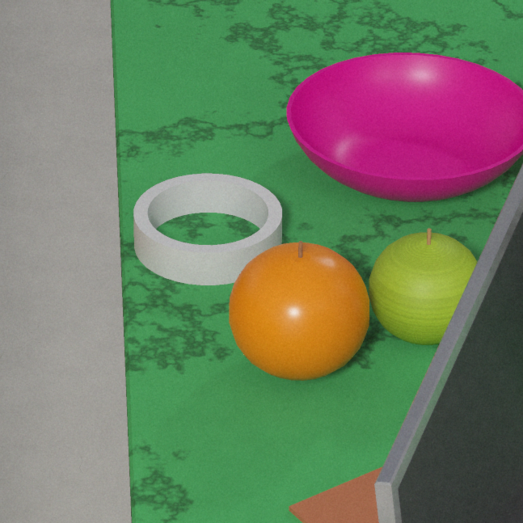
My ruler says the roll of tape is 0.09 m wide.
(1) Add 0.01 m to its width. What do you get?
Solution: 0.1 m
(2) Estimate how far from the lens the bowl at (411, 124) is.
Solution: roughly 1.95 m
